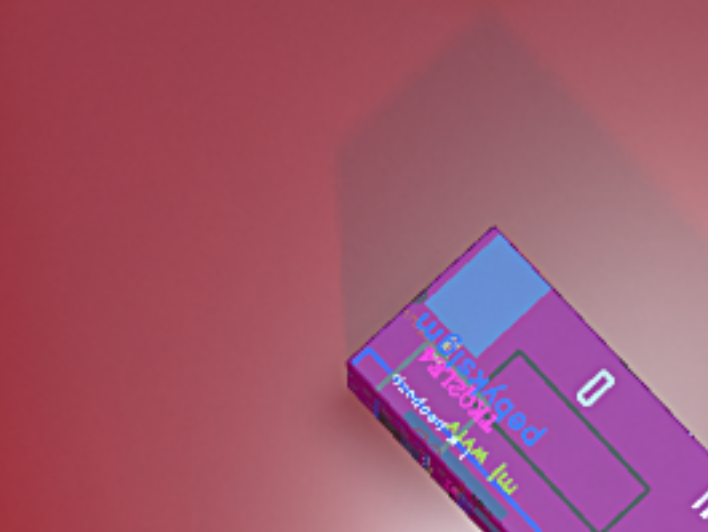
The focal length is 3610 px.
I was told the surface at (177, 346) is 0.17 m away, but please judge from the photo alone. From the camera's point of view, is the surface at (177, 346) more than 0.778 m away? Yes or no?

yes

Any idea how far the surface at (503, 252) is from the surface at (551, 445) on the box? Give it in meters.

Around 0.063 m.

